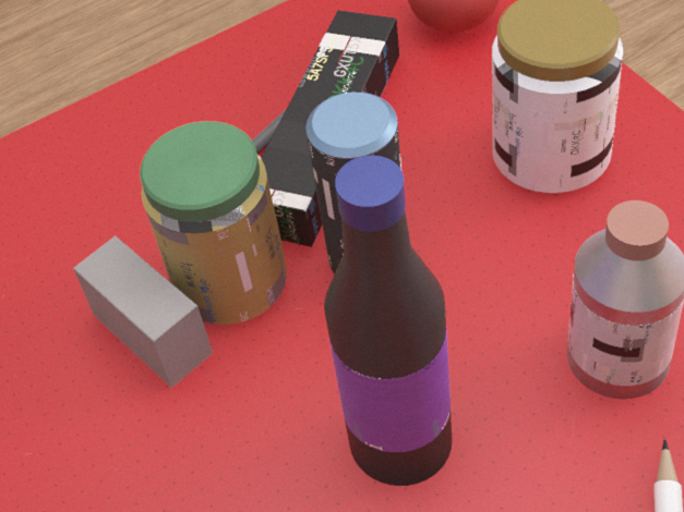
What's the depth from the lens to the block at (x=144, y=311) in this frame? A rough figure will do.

about 70 cm

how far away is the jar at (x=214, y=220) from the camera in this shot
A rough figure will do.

about 67 cm

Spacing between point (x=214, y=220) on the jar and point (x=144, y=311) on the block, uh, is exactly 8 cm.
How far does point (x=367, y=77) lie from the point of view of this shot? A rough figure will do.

about 87 cm

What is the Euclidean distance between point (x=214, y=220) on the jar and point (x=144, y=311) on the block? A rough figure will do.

8 cm

